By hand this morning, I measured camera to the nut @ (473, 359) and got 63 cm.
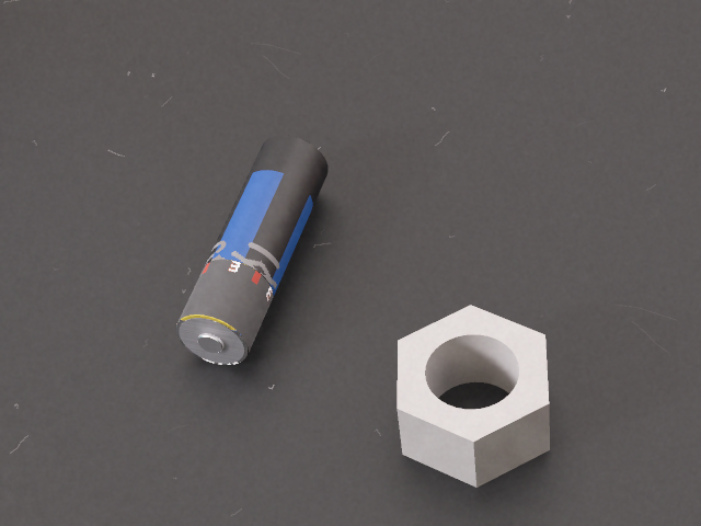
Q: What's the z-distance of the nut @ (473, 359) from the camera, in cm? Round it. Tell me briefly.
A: 63 cm from the camera.
